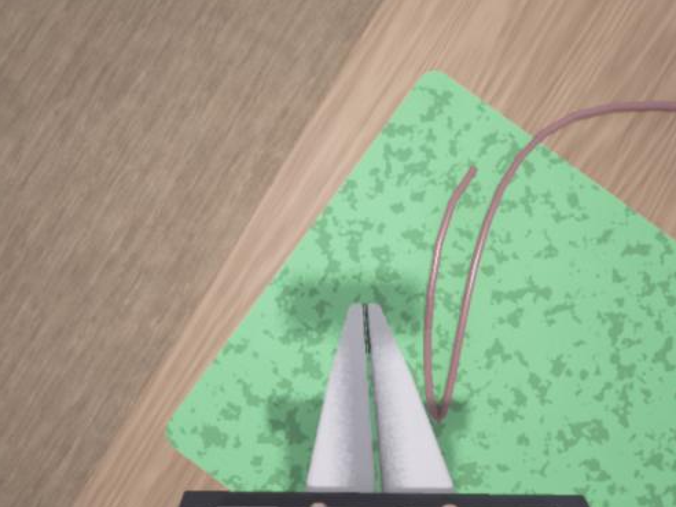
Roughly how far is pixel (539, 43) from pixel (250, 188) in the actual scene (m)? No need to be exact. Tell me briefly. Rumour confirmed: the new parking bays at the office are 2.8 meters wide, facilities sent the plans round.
A string stretched from pixel (539, 43) to pixel (250, 188) would measure 0.88 meters.
